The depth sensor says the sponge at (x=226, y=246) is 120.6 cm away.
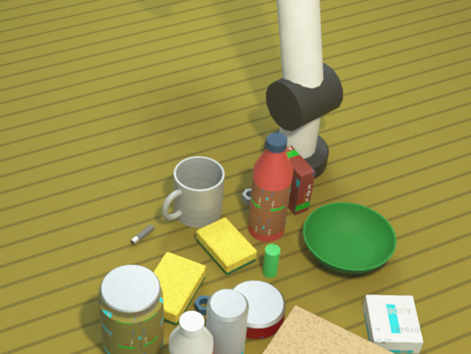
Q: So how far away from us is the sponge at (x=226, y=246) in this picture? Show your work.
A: Depth ≈ 120.6 cm (from the question)
There's nothing to calculate: the depth is 120.6 cm.
